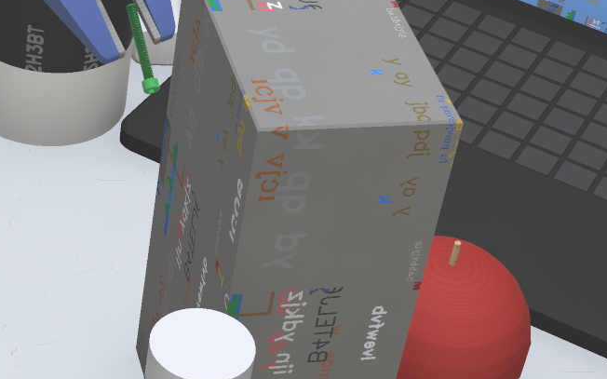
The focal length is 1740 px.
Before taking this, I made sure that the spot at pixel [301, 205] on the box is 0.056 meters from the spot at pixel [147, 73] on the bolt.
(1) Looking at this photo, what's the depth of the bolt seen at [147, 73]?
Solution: 0.397 meters
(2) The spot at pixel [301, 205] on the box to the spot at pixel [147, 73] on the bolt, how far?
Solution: 0.056 meters
